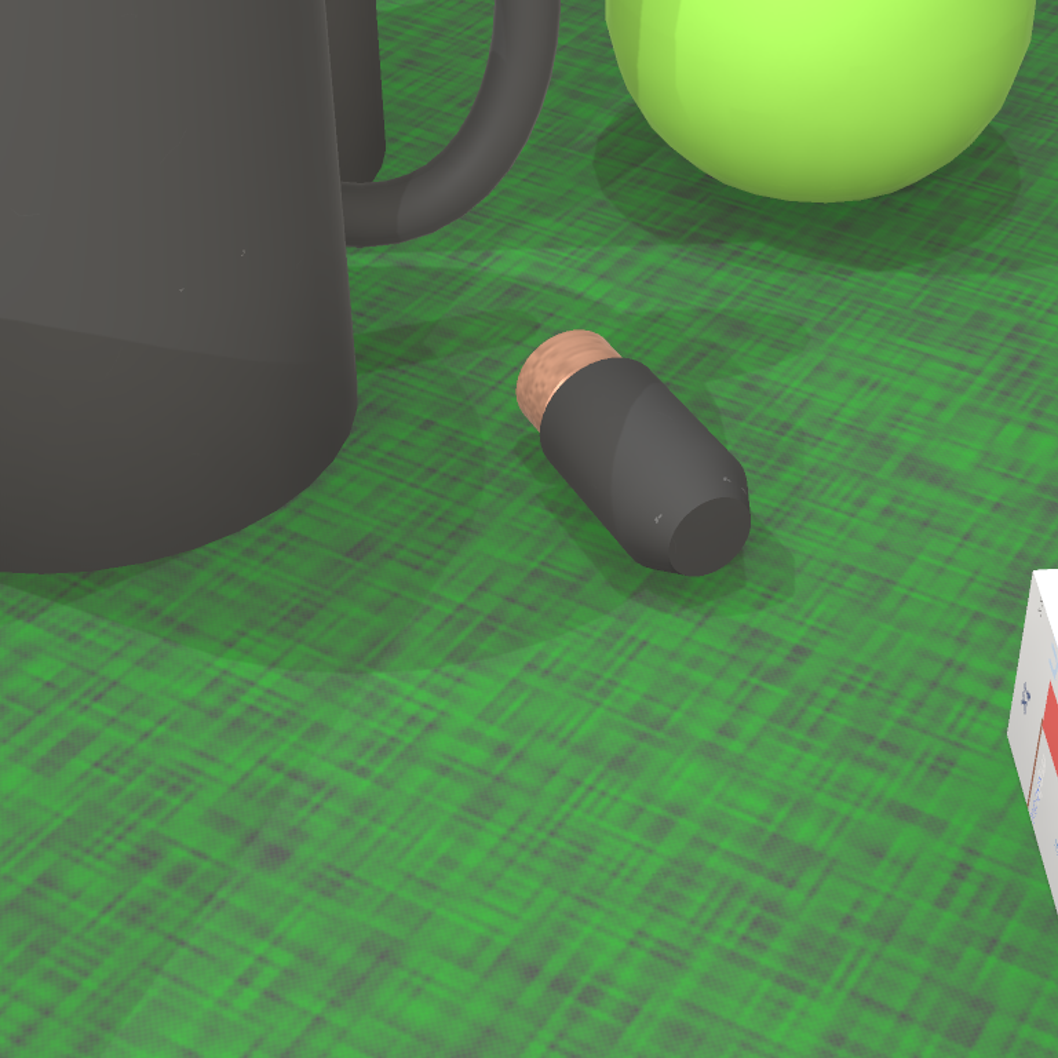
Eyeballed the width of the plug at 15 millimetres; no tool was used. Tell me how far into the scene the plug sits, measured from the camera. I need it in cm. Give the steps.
True size ≈ 2.0 cm
Endpoints: (584, 502), (683, 406)
Apparent size = sqrt((683 - 584)^2 + (502 - 406)^2) = 138 px
Focal length ≈ 2170 px
Depth = focal length * true size / apparent size = 2170 * 2.0 / 138 = 31.4 cm
